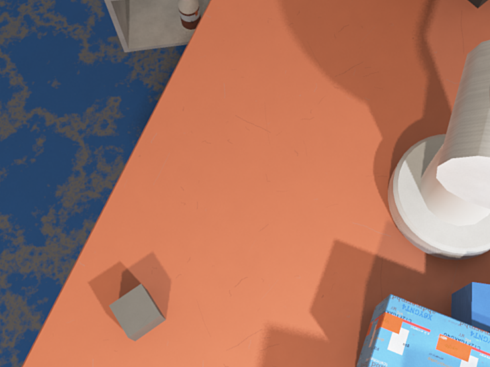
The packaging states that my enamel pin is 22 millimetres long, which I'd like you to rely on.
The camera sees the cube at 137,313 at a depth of 554 millimetres.
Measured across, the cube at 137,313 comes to 35 millimetres.
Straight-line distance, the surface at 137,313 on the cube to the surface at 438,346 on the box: 259 millimetres.
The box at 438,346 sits 500 millimetres from the camera.
